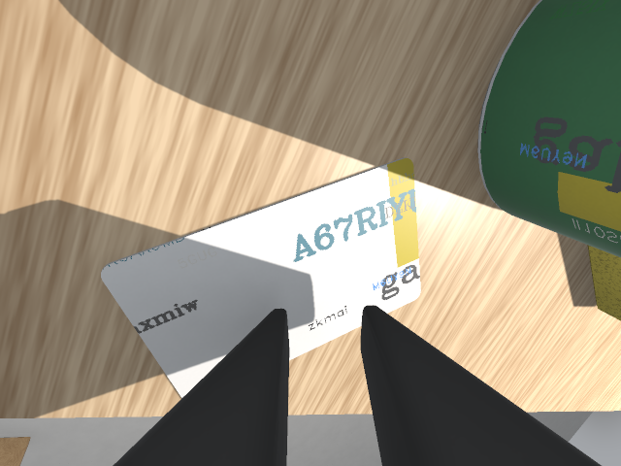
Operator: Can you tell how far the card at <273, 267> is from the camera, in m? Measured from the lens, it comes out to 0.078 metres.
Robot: 0.078 metres
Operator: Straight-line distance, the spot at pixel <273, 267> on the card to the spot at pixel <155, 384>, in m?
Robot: 0.042 metres
